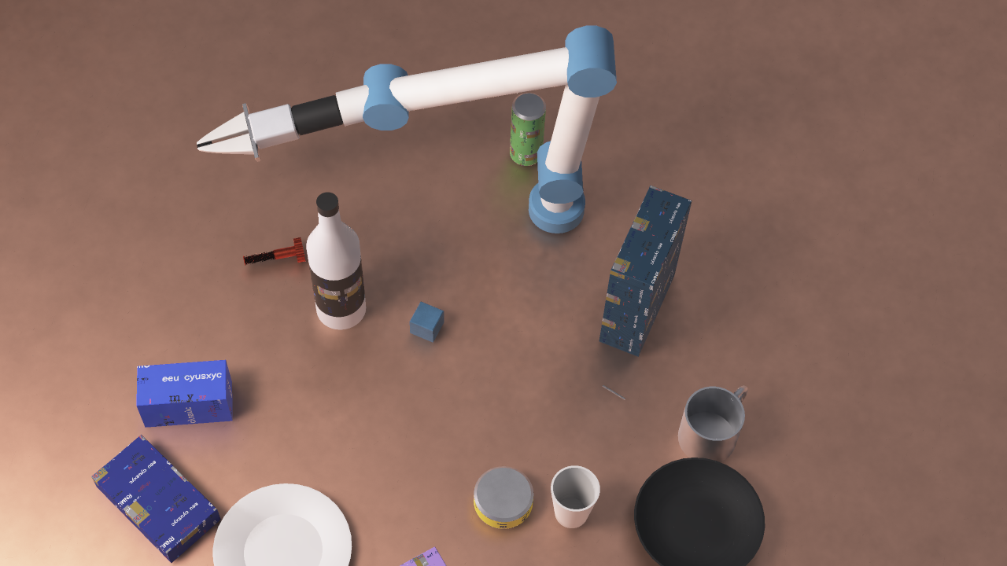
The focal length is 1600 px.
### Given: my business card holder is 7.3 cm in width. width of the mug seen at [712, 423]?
9 cm

